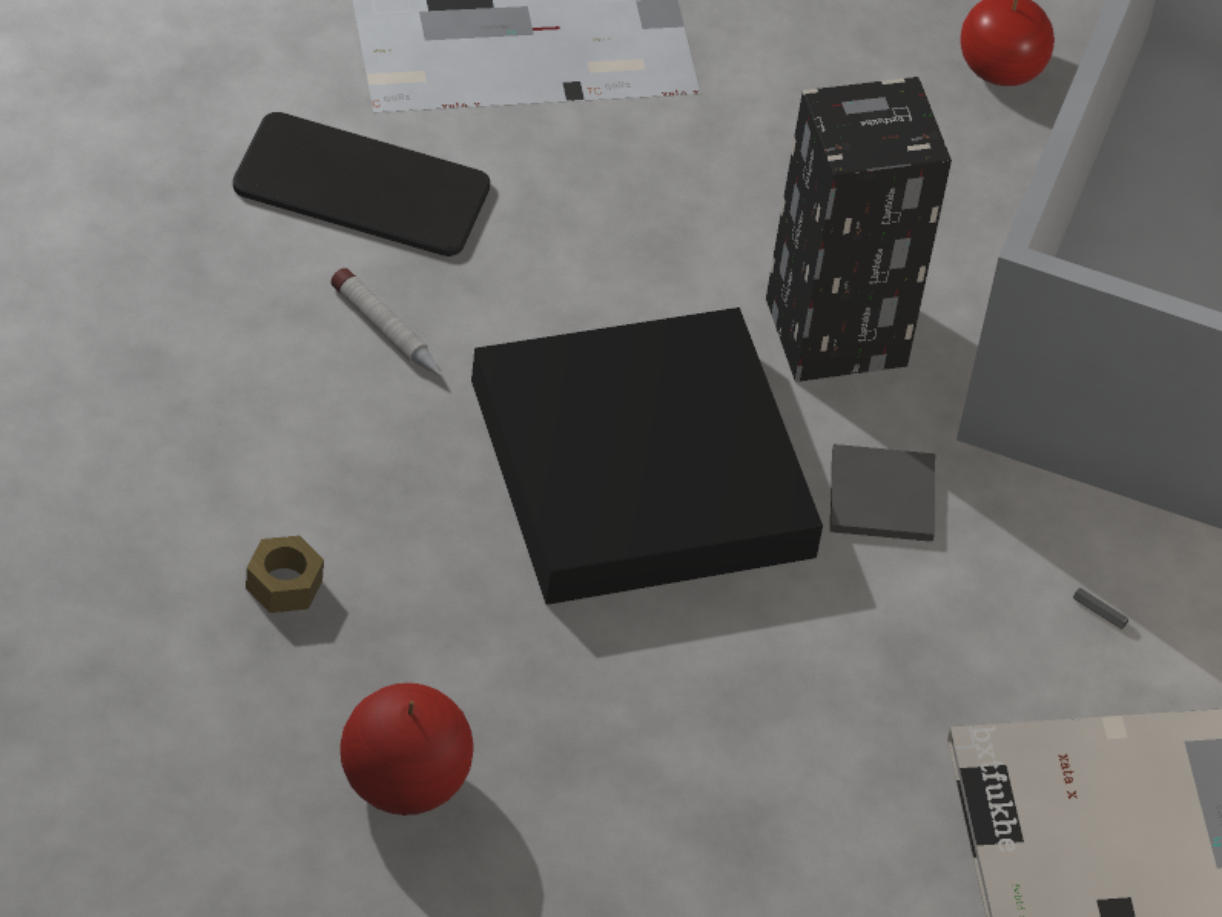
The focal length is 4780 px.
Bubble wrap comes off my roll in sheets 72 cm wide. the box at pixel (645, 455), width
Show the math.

Distance ≈ 282.7 cm
Edges: (503, 477), (785, 428)
Size in the image = sqrt((785 - 503)^2 + (477 - 428)^2) = 286 px
Actual size = distance * size in the image / focal length = 282.7 * 286 / 4780 = 16.9 cm
